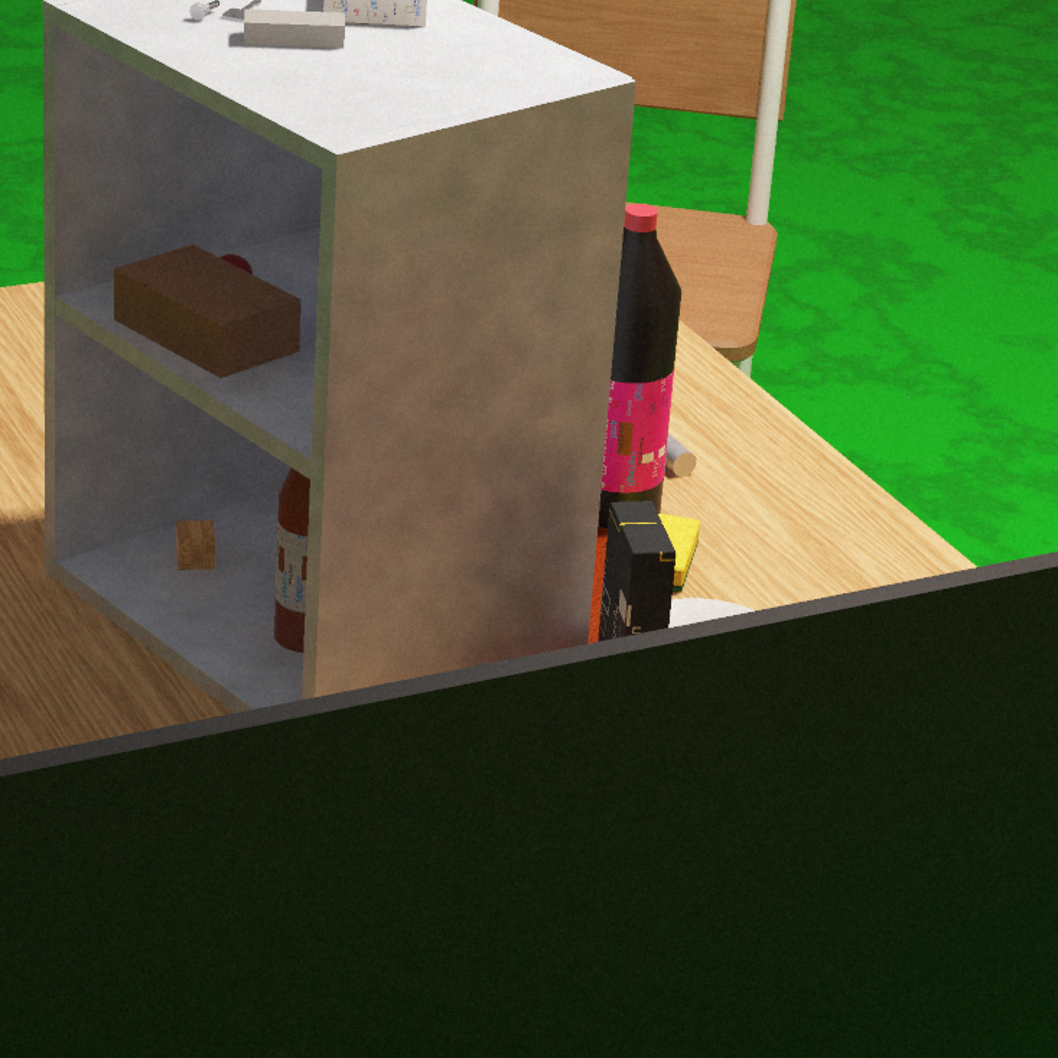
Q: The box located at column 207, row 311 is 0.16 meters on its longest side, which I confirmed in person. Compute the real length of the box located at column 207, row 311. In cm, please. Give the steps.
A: Real size = 16.0 cm (from the question)
Answer: 16.0 cm
